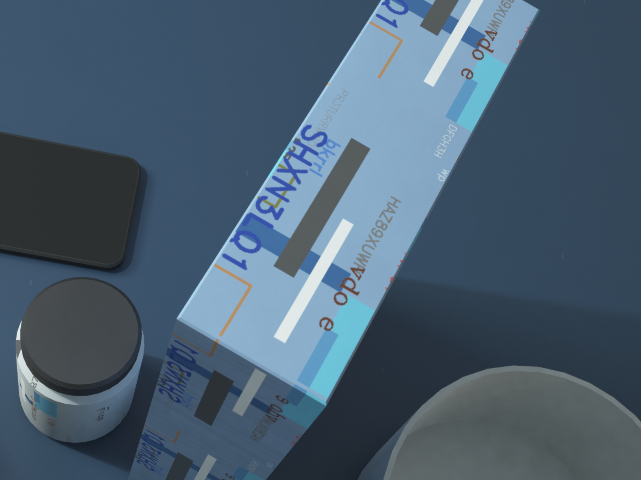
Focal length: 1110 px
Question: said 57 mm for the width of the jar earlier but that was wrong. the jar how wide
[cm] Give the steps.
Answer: Distance ~ 55.5 cm
Opposite edges: (17, 362), (143, 357)
Size in pixels = sqrt((143 - 17)**2 + (362 - 357)**2) = 126 px
Physical size = distance * size in pixels / focal length = 55.5 * 126 / 1110 = 6.3 cm
